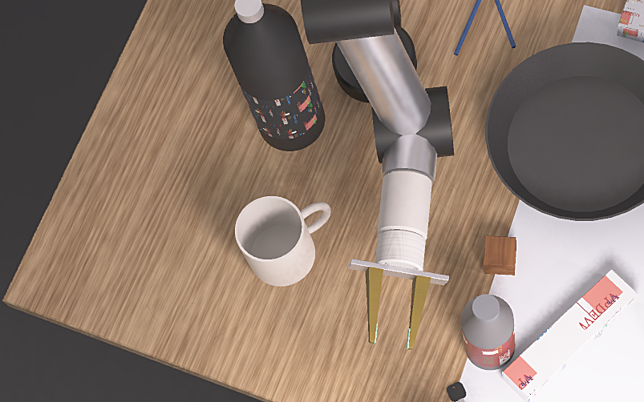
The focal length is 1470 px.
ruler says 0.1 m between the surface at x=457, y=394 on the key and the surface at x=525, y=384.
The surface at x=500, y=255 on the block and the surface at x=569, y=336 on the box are 0.15 m apart.
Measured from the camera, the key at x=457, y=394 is 2.01 m away.
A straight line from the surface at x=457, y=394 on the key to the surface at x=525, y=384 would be 0.1 m long.
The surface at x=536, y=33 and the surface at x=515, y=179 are 0.24 m apart.
